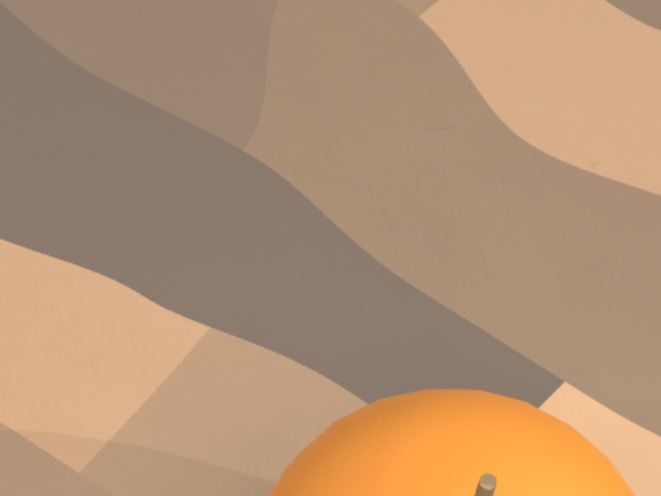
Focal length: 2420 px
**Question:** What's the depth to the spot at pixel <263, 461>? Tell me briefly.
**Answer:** About 41 centimetres from the camera.

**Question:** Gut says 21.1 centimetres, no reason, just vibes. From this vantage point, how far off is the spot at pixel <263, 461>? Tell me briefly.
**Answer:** Depth: 41 centimetres.

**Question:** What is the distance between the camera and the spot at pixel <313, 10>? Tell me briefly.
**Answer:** Its depth is about 46.2 centimetres.

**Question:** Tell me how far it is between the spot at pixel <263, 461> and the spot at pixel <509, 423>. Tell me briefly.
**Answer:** 6.7 centimetres

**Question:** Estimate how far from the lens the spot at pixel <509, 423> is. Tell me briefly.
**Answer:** The spot at pixel <509, 423> sits about 35.6 centimetres away.

